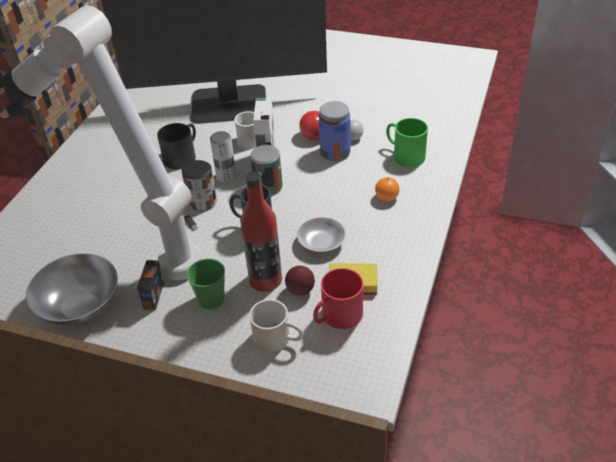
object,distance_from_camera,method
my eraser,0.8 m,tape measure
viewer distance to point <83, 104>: 3 m
